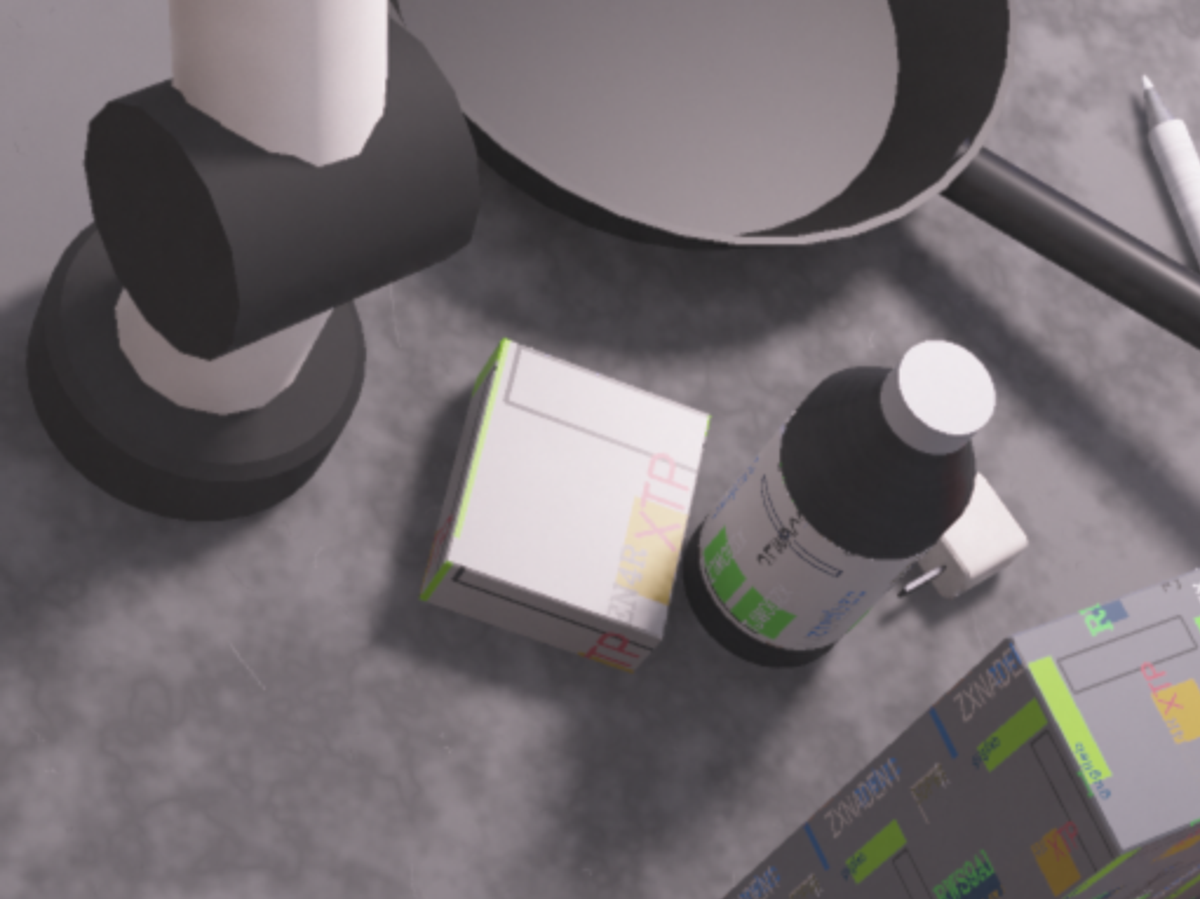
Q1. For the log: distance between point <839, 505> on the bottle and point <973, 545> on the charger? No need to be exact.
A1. 12 cm

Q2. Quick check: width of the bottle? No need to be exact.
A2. 6 cm

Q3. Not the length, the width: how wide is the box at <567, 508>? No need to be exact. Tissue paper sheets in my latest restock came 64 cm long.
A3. 7 cm

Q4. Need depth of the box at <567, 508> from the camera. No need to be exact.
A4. 100 cm

